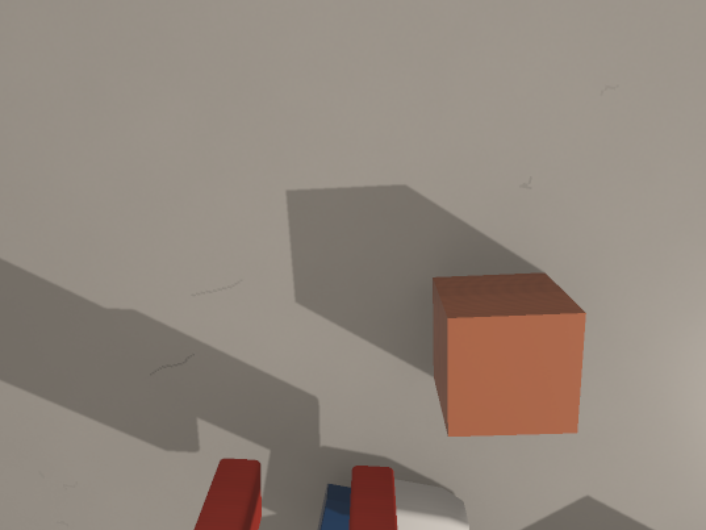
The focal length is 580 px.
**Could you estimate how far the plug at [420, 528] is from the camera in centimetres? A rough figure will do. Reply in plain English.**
The camera sees the plug at [420, 528] at a depth of 14 cm.

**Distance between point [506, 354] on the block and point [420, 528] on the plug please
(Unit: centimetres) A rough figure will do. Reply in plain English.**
The straight-line distance between point [506, 354] on the block and point [420, 528] on the plug is 6 cm.

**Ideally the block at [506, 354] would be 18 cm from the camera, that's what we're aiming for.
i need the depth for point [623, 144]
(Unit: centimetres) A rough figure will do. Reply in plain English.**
Point [623, 144] sits 13 cm from the camera.

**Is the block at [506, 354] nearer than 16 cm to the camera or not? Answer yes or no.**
yes

